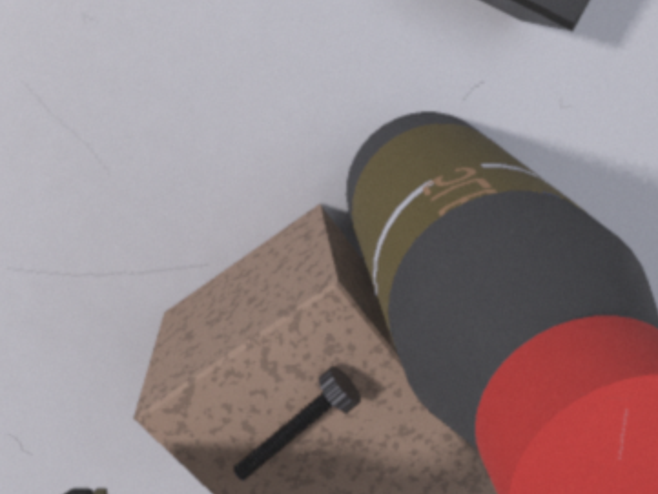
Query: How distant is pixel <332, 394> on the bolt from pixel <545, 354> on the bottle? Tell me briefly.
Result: It's about 6.2 cm.
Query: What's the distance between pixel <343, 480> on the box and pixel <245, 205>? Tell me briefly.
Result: About 7.4 cm.
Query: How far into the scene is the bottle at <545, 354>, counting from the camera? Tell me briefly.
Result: 8.1 cm or so.
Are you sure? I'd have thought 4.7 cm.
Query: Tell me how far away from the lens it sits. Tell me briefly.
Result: Its depth is about 8.1 cm.
